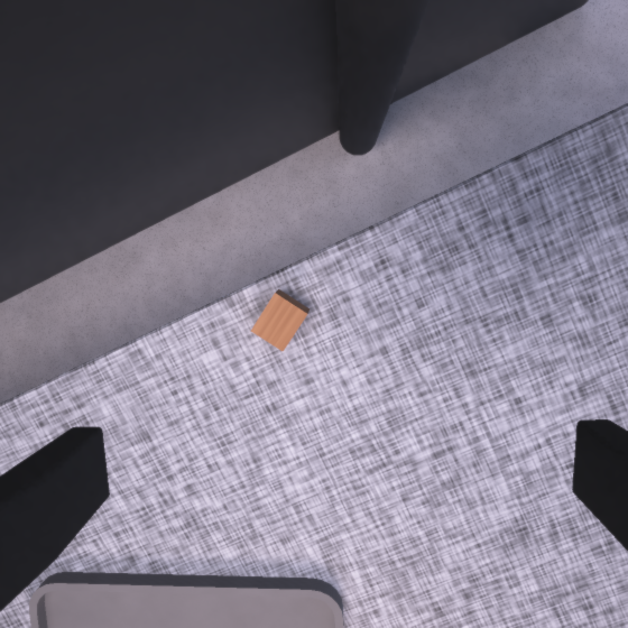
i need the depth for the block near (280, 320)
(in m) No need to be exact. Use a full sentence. The camera is separated from the block near (280, 320) by 0.36 meters.
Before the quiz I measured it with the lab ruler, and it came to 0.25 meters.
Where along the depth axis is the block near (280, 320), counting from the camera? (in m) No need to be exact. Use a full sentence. The camera is separated from the block near (280, 320) by 0.25 meters.
